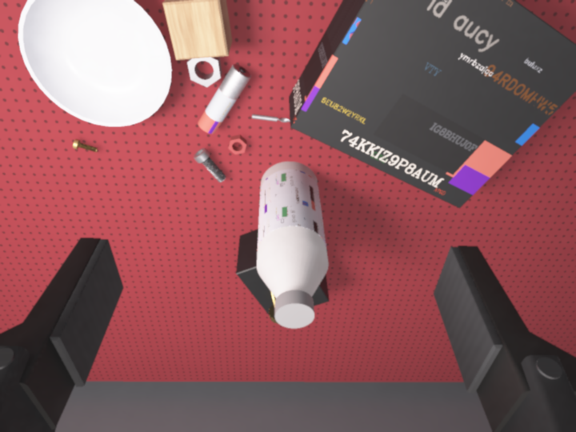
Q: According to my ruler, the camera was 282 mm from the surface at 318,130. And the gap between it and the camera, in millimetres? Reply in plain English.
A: The range from the camera to the surface at 318,130 is 282 mm.
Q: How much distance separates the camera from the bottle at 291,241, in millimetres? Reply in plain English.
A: Relative to the camera, the bottle at 291,241 sits at a depth of 279 mm.
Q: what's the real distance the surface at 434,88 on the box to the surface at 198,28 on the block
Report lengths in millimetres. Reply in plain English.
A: The Euclidean distance from the surface at 434,88 on the box to the surface at 198,28 on the block measures 150 mm.
